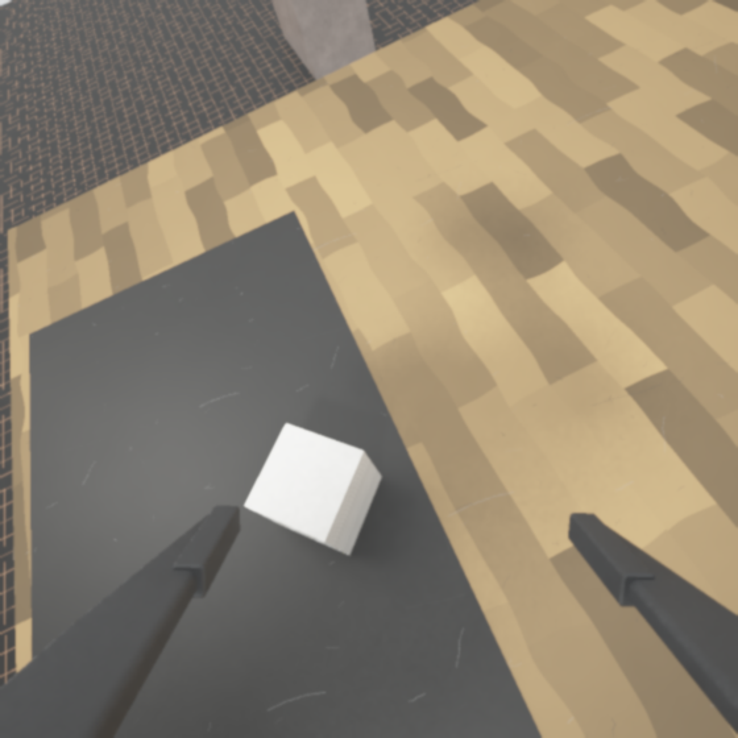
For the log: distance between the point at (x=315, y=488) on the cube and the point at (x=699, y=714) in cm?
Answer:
16.8 centimetres
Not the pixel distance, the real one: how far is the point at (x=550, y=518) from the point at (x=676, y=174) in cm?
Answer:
22.9 centimetres
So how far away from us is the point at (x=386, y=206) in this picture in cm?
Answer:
34.1 centimetres
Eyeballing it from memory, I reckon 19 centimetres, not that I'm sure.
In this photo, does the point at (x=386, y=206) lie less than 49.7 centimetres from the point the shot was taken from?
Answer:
yep
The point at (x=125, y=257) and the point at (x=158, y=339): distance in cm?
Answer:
9.4 centimetres
